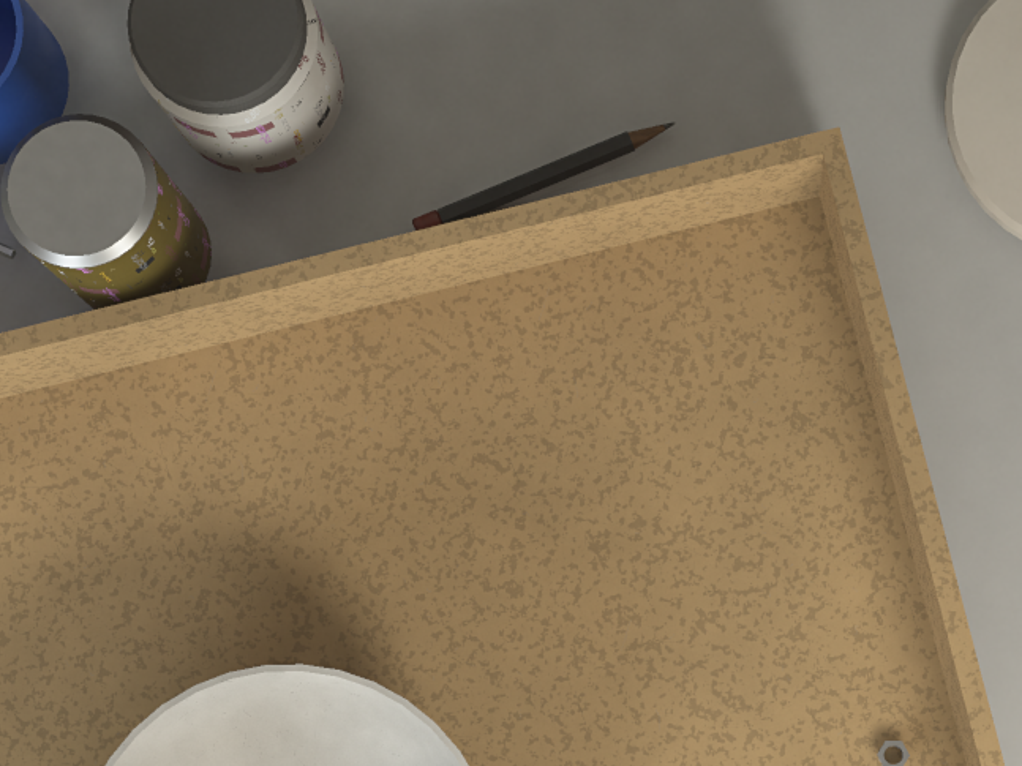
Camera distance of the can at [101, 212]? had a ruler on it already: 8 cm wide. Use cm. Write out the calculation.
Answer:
Real size ~ 8.0 cm, as given
Opposite edges: (46, 265), (163, 169)
Size in the image = sqrt((163 - 46)**2 + (265 - 169)**2) = 151 px
Focal length ~ 2760 px
Distance = focal length * real size / size in the image = 2760 * 8.0 / 151 = 146.2 cm
